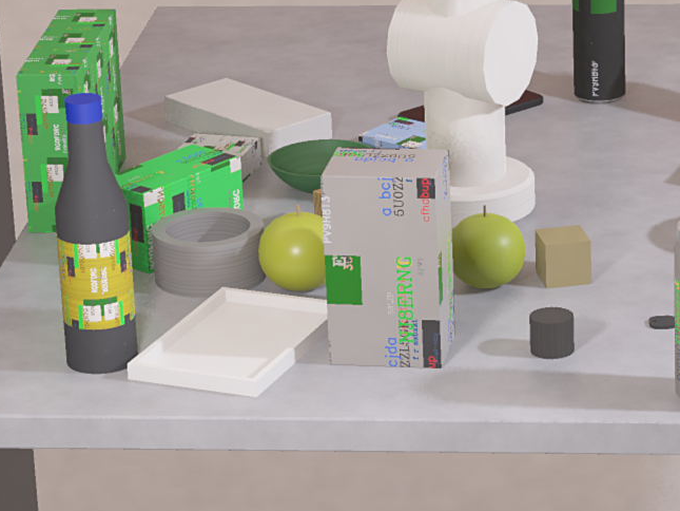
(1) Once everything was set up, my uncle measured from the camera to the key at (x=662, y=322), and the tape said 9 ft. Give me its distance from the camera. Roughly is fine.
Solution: 9 ft
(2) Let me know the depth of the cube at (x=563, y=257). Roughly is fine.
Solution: approx. 9 ft
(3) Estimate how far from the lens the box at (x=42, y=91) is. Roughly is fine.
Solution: approx. 10 ft
